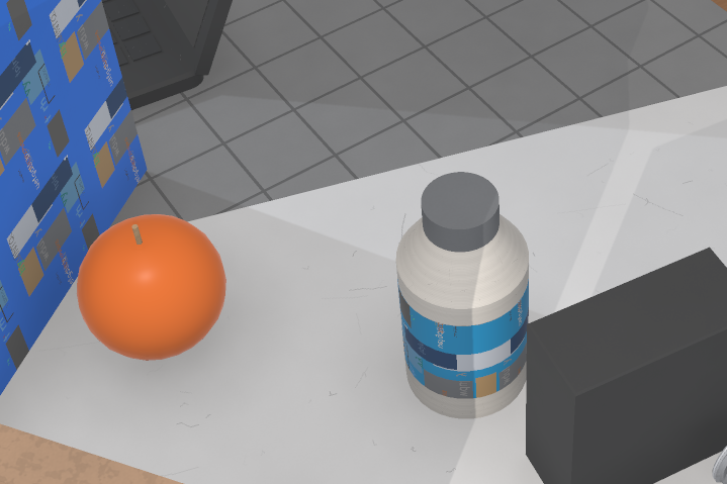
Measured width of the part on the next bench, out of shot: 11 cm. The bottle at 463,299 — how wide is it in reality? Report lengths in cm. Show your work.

Distance from the camera ~ 54.3 cm
Edge pixels: (399, 295), (528, 295)
Apparent size = 528 - 399 = 129 px
Focal length ~ 1370 px
Real size = distance from the camera * apparent size / focal length = 54.3 * 129 / 1370 = 5.1 cm
